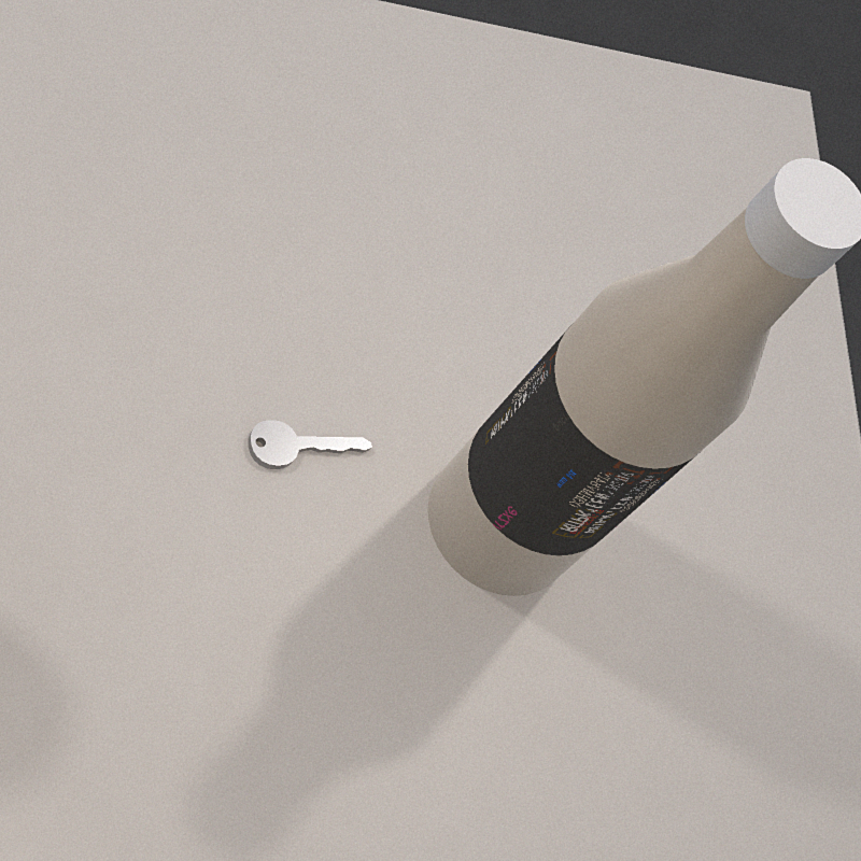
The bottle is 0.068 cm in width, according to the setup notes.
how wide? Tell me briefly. About 5.8 cm, going by the photo. Is 0.068 cm a typo?
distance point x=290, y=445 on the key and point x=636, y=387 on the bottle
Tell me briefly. Around 16.3 cm.
